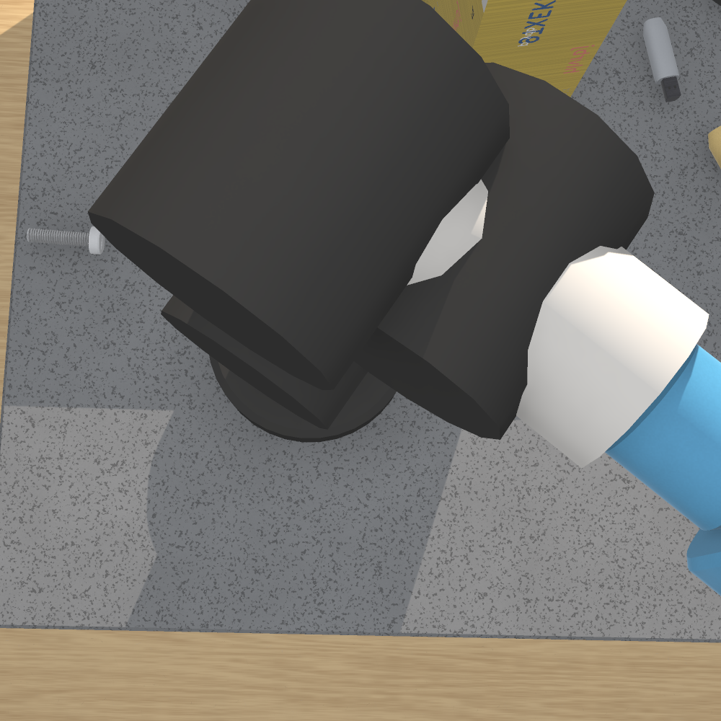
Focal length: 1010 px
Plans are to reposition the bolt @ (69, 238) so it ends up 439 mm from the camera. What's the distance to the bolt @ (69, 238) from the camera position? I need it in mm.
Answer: 554
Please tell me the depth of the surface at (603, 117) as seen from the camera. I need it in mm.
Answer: 588
